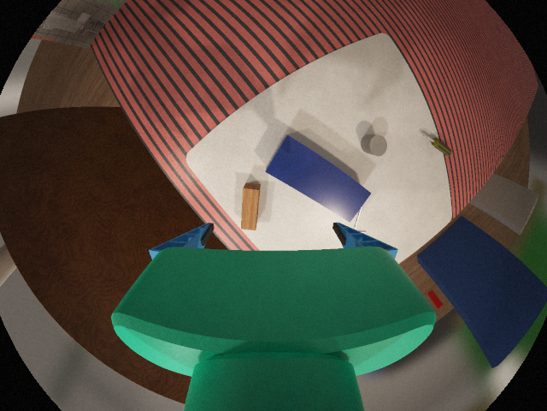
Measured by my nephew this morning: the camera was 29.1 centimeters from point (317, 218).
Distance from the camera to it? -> 29.1 centimeters
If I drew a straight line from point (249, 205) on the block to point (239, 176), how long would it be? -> 4.8 centimeters
